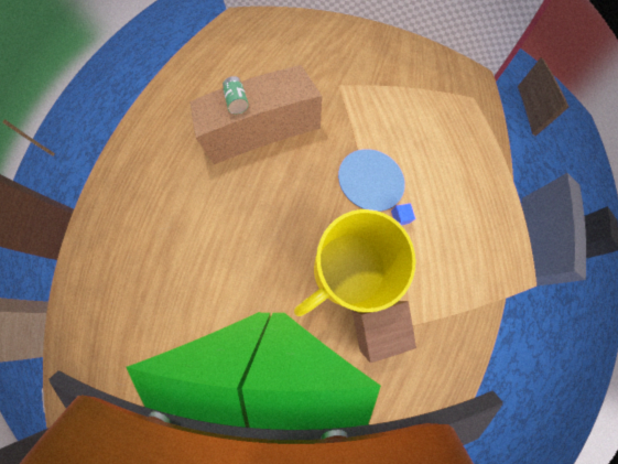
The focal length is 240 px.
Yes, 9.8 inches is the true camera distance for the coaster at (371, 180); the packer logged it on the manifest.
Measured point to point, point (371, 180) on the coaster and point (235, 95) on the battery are 6.5 inches apart.
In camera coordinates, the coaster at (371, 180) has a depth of 9.8 inches.
